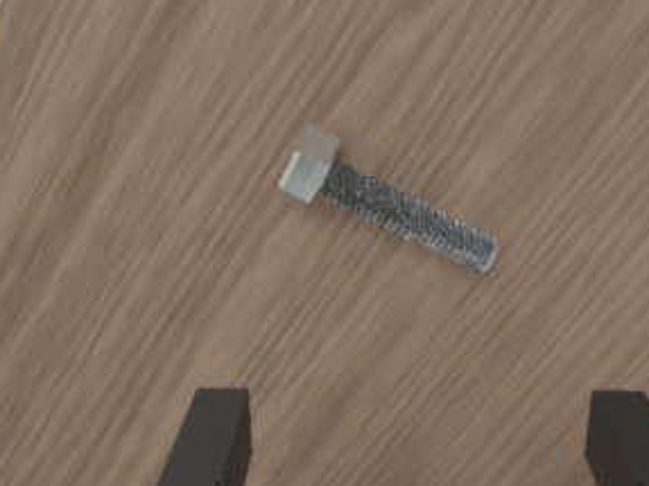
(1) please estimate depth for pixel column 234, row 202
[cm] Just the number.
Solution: 26.9
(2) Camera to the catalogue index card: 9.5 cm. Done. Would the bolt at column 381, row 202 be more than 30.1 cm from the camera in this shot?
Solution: No.
